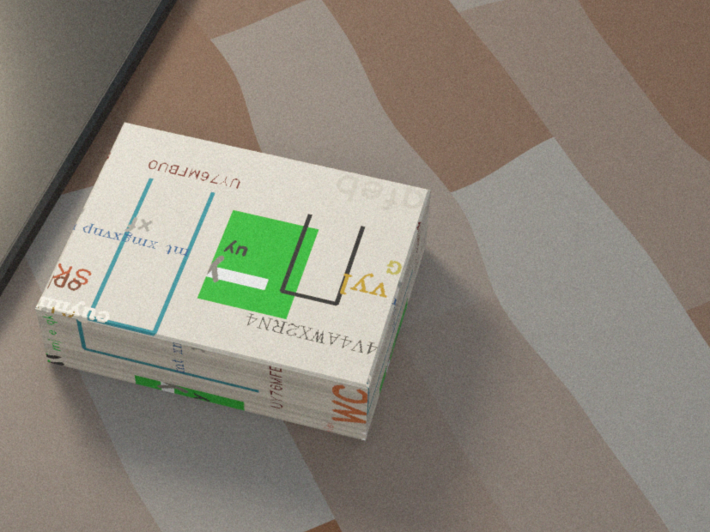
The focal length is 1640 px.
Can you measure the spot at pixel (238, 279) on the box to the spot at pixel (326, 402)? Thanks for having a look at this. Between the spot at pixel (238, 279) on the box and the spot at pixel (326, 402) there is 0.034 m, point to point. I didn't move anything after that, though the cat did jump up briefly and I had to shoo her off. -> It comes to 0.034 m.
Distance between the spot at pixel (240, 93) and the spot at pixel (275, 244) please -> I get 0.071 m.
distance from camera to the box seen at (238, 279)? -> It's 0.362 m away.
